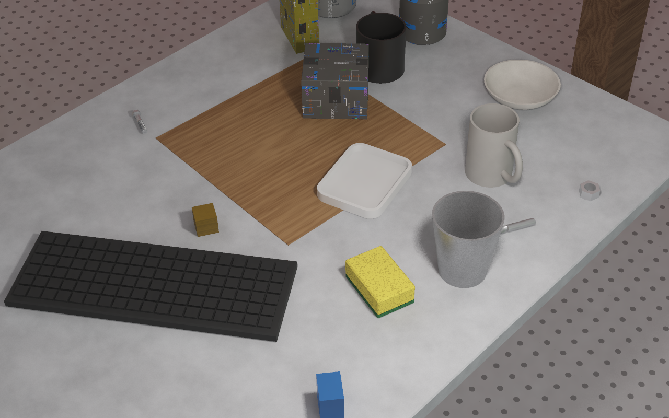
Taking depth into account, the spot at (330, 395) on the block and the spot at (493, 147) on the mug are 0.45 metres apart.
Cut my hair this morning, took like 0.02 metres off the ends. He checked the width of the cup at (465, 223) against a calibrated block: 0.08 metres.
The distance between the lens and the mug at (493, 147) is 1.43 metres.
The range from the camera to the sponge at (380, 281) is 1.31 metres.
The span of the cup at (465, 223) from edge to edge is 0.08 metres.
